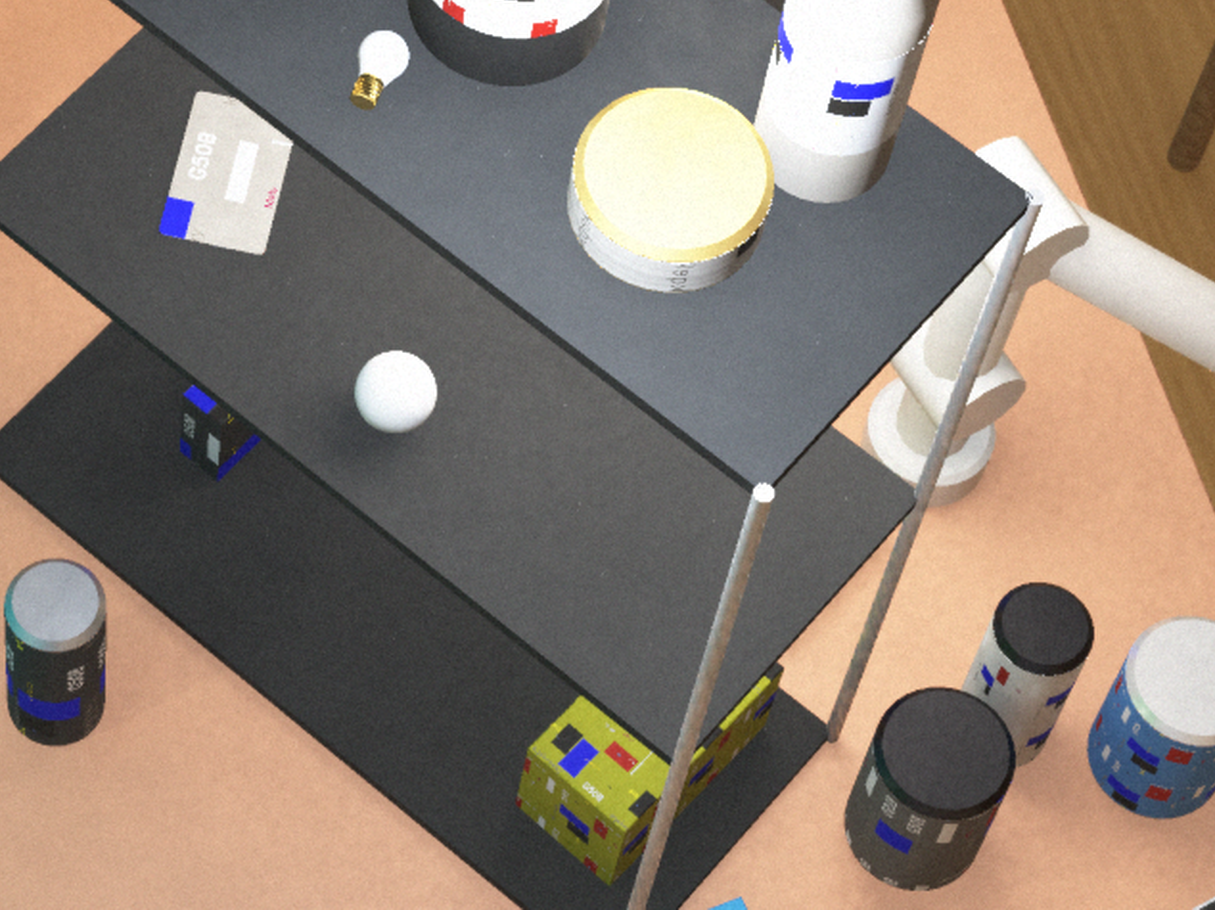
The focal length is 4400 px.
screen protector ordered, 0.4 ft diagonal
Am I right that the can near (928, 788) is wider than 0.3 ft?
No.
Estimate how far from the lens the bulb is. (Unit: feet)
6.2 ft.
